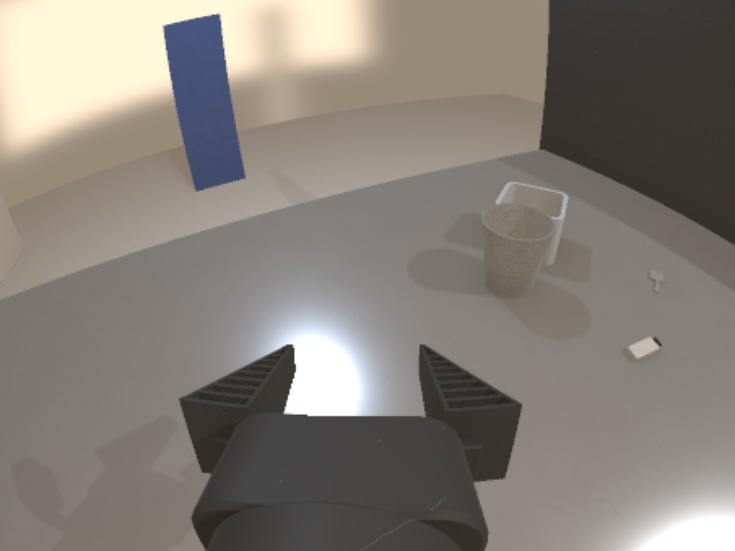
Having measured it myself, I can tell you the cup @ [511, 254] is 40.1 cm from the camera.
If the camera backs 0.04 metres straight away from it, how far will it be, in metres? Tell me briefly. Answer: That would be 0.441 metres.
